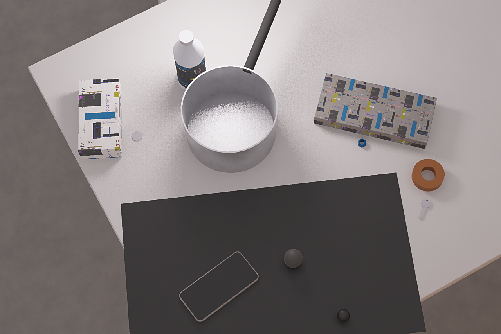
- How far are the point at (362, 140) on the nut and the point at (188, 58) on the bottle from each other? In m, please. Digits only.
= 0.41
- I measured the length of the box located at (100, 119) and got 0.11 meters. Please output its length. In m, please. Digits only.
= 0.11
